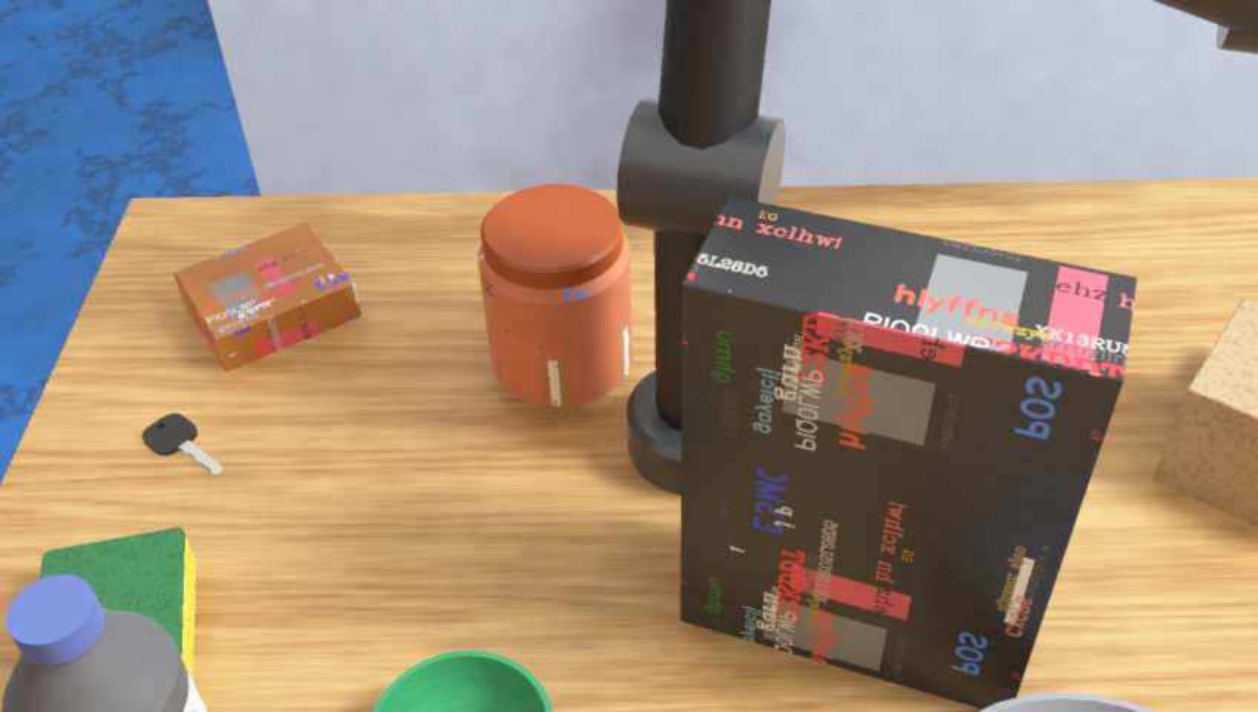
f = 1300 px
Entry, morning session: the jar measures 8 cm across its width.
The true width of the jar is 8 cm.
